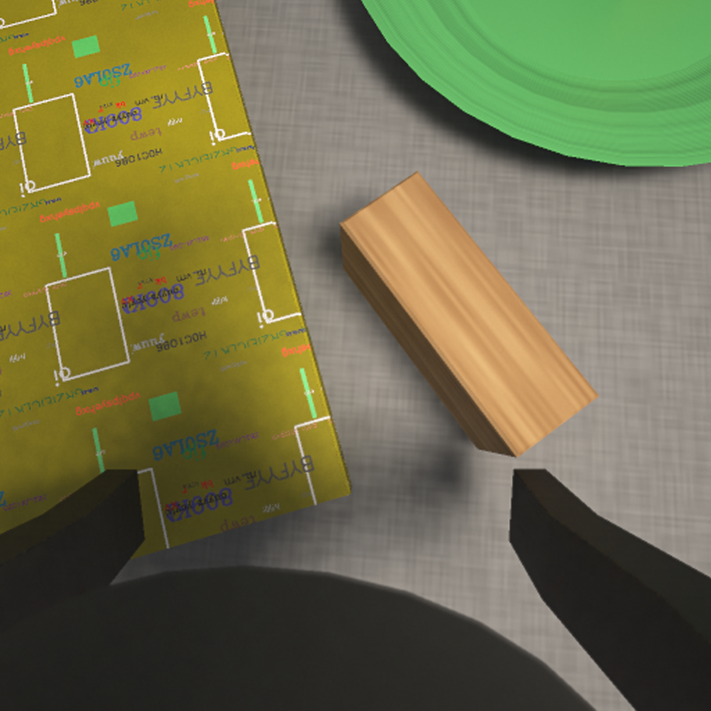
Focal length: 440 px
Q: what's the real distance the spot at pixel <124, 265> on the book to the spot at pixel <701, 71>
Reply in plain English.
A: As the crow flies, the spot at pixel <124, 265> on the book to the spot at pixel <701, 71> is 23.9 cm.
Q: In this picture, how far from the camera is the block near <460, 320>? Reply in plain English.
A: The camera is separated from the block near <460, 320> by 12.8 cm.
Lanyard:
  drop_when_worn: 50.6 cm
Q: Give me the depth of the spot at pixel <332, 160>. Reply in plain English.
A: The camera sees the spot at pixel <332, 160> at a depth of 18.2 cm.
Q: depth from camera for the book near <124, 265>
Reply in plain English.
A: In camera coordinates, the book near <124, 265> has a depth of 15.2 cm.
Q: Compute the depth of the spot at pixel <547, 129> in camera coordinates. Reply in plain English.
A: The distance from the camera to the spot at pixel <547, 129> is 16.3 cm.
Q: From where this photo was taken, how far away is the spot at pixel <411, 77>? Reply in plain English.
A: Along the camera's viewing axis, the spot at pixel <411, 77> is 18.8 cm out.
